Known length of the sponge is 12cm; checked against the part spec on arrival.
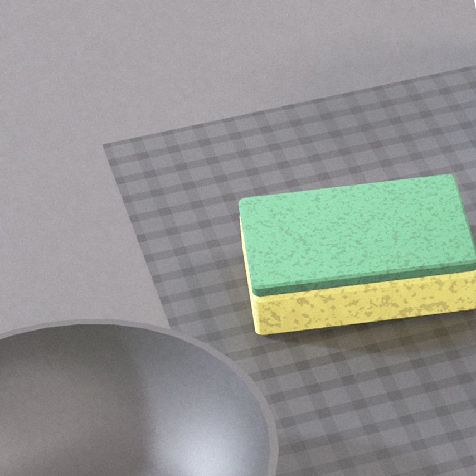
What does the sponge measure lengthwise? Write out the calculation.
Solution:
Physical span = 12.0 cm, as given
There's nothing to calculate: the length is 12.0 cm.
